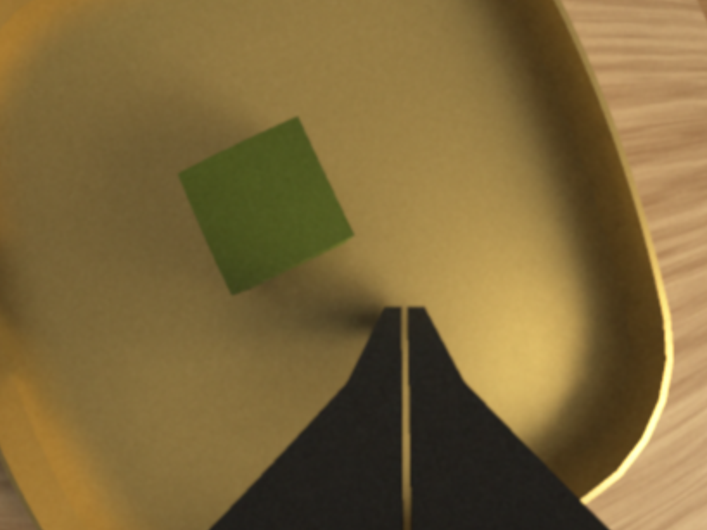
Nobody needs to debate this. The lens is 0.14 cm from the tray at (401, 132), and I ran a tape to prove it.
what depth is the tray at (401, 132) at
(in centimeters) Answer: I think there's been a mix-up: it looks like 14.7 cm, not 0.14 cm.
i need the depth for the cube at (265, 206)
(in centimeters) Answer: 10.9 cm.
